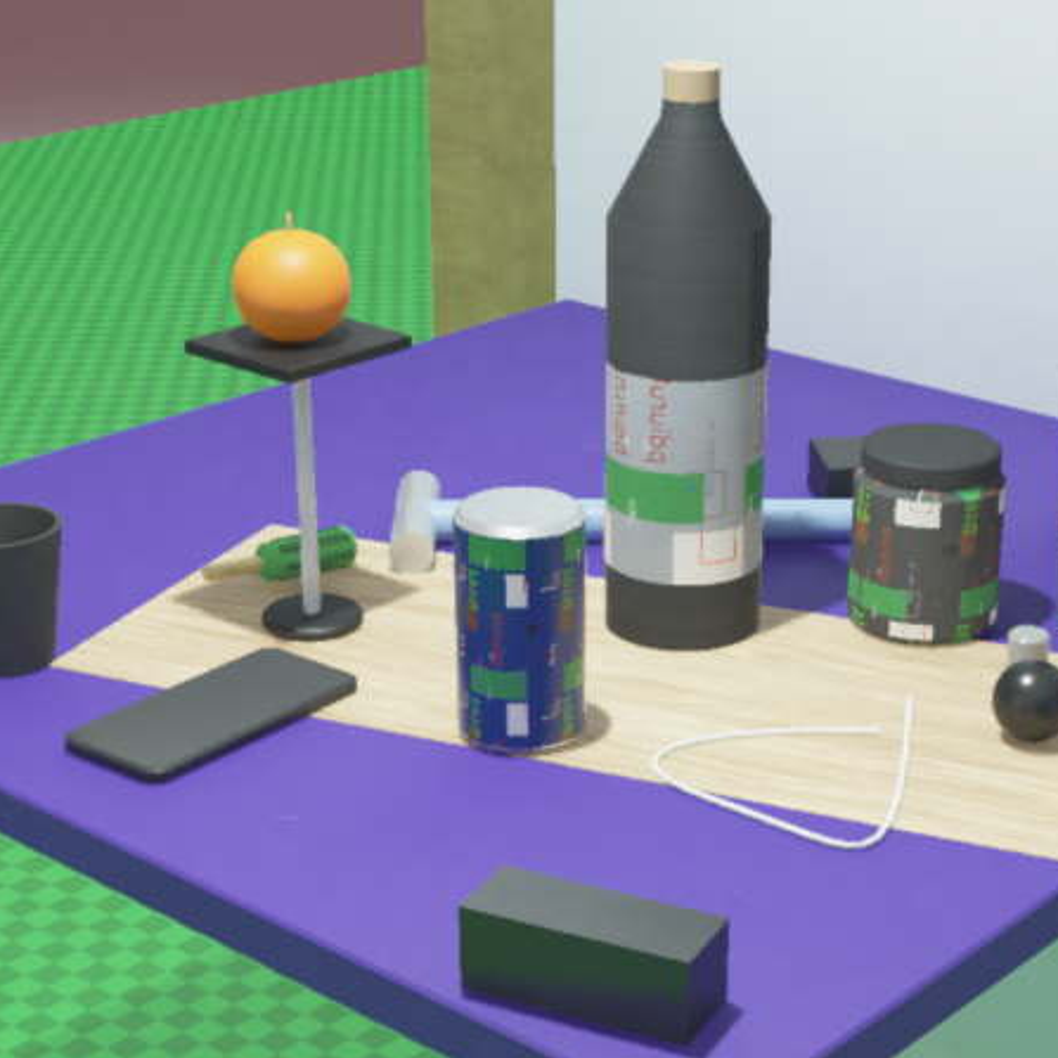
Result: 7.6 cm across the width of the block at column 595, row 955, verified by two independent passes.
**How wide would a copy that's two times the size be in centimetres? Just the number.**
15.2

